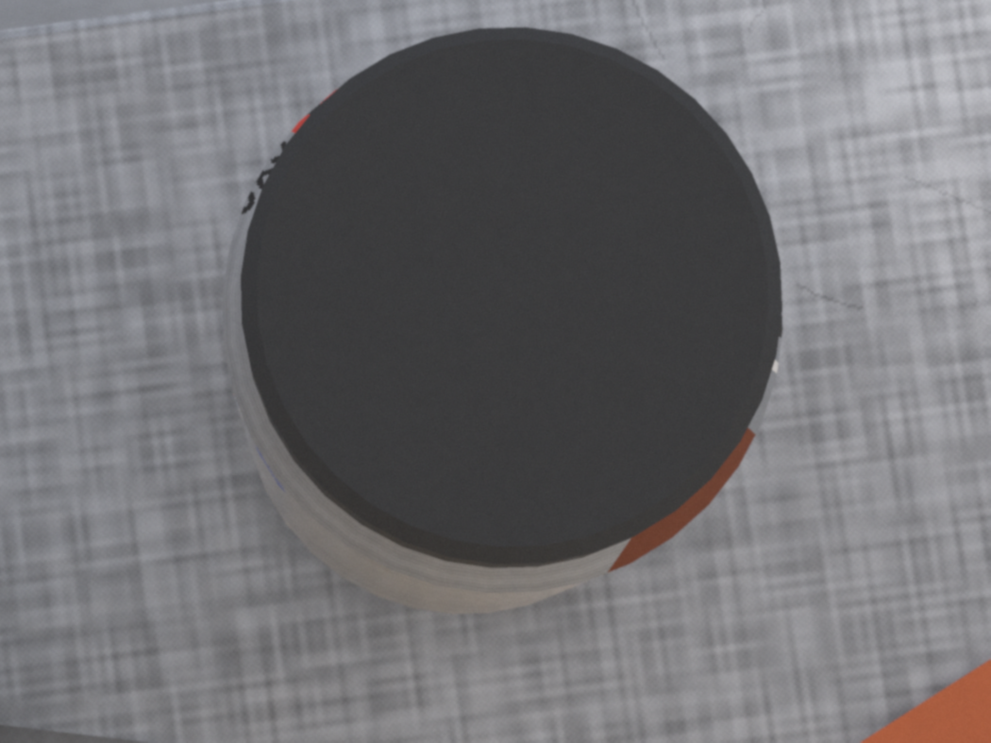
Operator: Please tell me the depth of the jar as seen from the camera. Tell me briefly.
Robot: Around 34.9 cm.
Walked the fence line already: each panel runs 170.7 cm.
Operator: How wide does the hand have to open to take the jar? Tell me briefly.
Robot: Roughly 7.1 cm.
